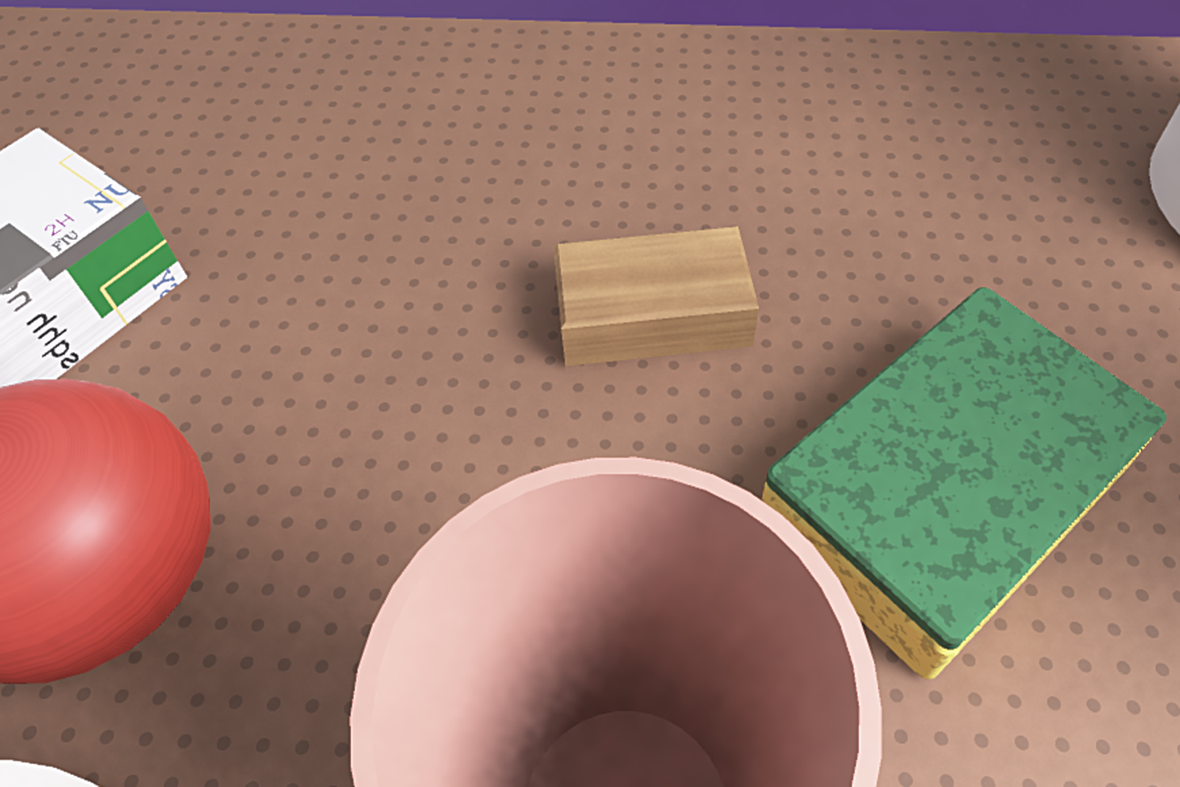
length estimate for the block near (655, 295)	6 cm
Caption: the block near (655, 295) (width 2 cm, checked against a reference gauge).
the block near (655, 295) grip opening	2 cm
